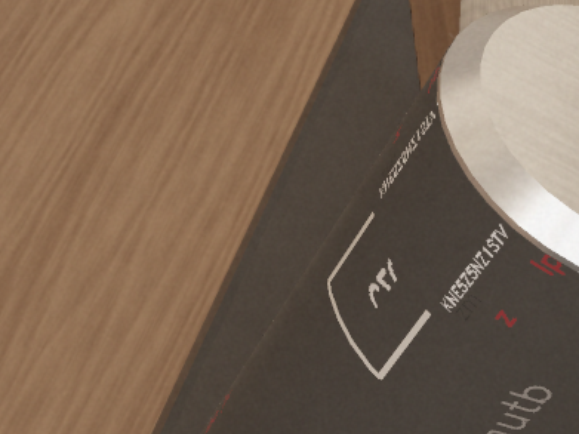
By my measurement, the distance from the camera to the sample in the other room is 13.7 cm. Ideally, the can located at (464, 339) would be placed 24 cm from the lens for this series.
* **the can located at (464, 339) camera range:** 25.9 cm
